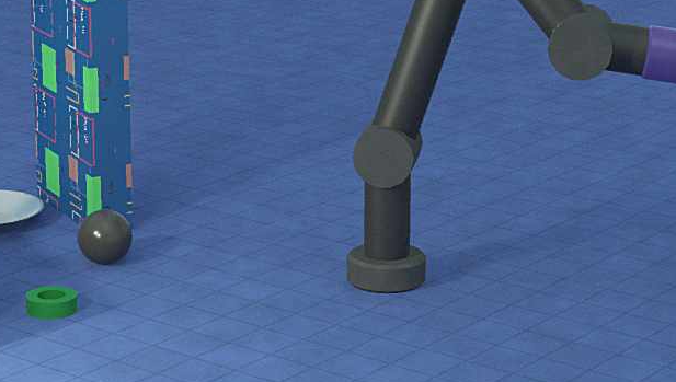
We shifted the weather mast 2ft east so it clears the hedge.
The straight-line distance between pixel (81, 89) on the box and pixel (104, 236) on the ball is 0.7ft.
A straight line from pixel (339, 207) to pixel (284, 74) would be 2.4ft long.
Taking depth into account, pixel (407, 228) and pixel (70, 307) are 1.3ft apart.
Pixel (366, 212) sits 8.2ft from the camera.
